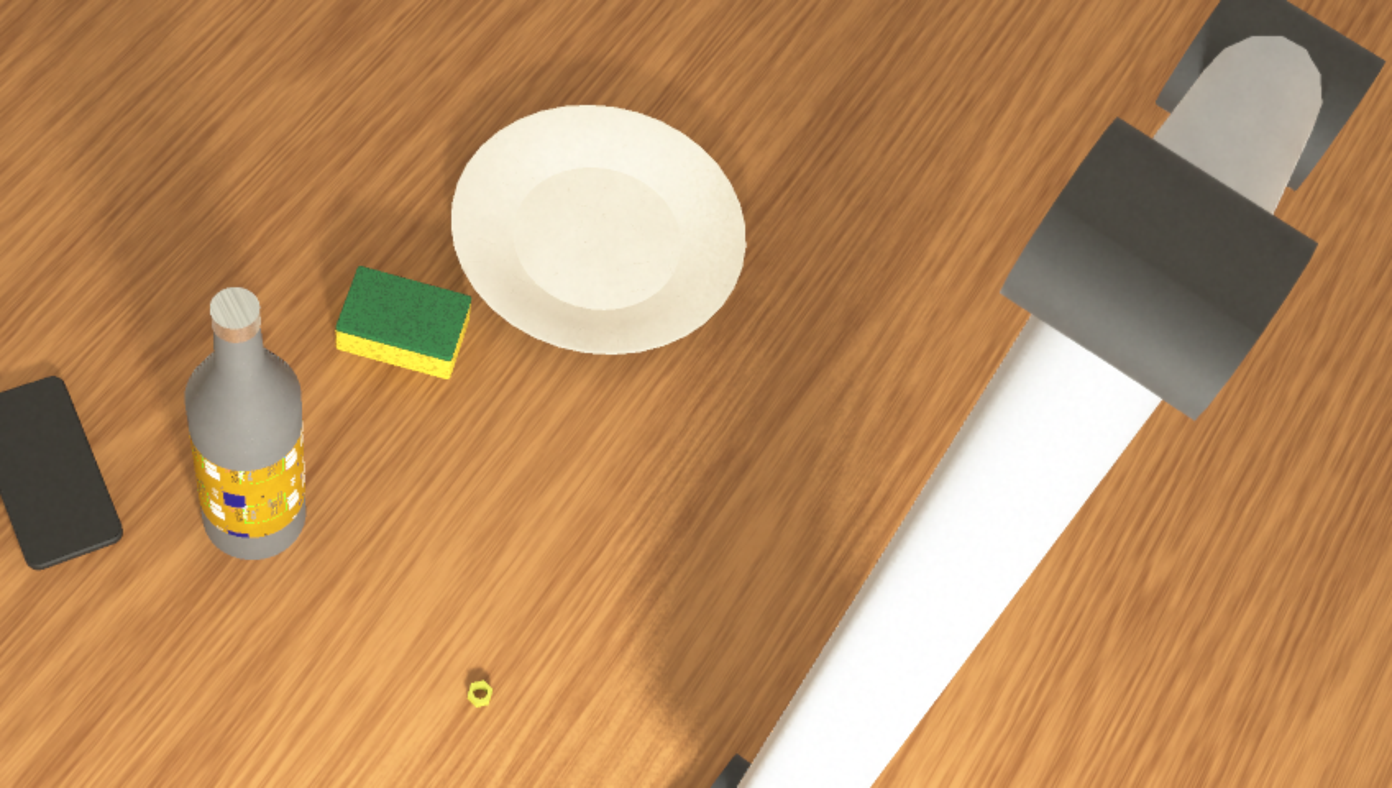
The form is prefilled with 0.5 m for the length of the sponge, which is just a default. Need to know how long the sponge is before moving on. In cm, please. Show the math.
Distance ≈ 151.4 cm
Edge pixels: (343, 306), (462, 338)
Apparent span = √((462 - 343)² + (338 - 306)²) = 123 px
Focal length ≈ 1940 px
Actual span = distance · apparent span / focal length = 151.4 · 123 / 1940 = 9.6 cm
